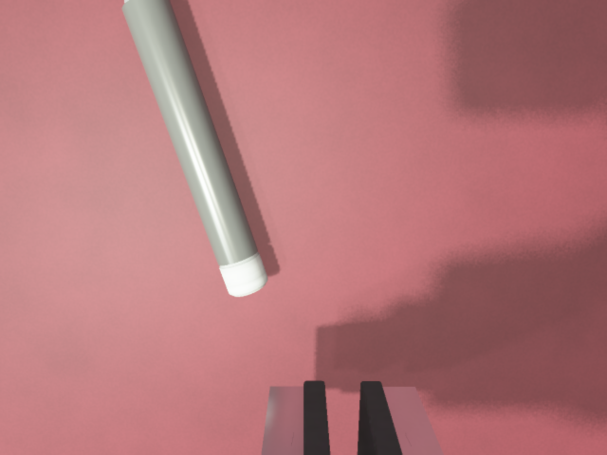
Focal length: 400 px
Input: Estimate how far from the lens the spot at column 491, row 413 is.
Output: 5.3 inches
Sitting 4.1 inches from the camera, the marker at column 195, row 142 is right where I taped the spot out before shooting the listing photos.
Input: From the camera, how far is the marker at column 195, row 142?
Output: 4.1 inches
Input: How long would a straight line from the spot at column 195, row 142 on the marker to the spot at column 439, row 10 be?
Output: 2.9 inches
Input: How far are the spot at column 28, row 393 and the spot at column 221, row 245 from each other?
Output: 3.4 inches
